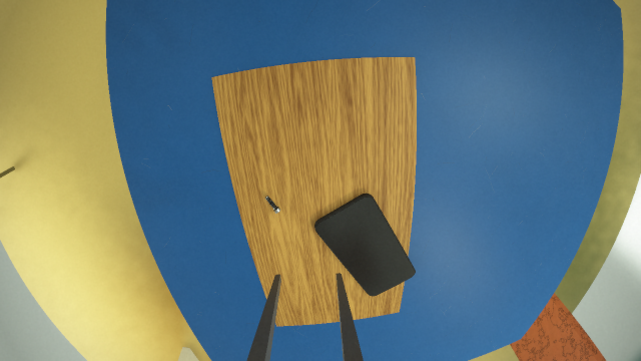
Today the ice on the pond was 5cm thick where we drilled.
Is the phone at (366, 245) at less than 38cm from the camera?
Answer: Yes
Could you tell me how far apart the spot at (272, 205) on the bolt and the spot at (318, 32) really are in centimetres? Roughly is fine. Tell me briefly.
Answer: About 19cm.
